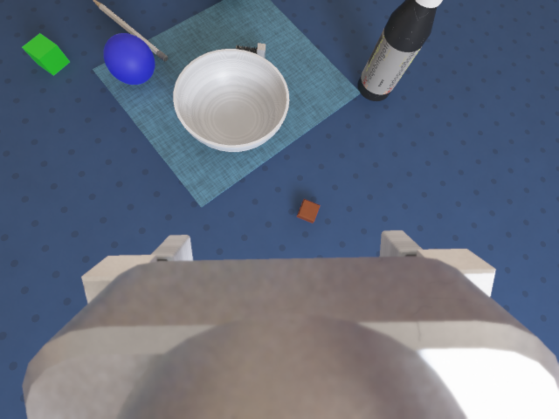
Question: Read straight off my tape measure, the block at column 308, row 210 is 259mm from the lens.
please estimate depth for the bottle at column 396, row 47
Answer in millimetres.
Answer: 241

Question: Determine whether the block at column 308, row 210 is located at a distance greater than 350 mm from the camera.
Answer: No.

